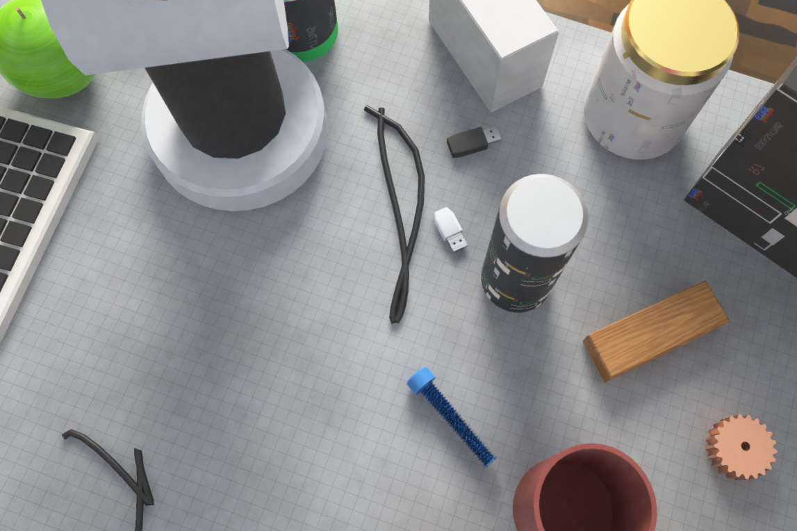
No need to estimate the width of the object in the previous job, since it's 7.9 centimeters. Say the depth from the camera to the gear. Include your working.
Real size: about 4.6 cm
Opposite edges: (707, 455), (773, 440)
Size in pixels = sqrt((773 - 707)^2 + (455 - 440)^2) = 68 px
Focal length: about 780 px
Depth = focal length * real size / size in pixels = 780 * 4.6 / 68 = 52.8 cm
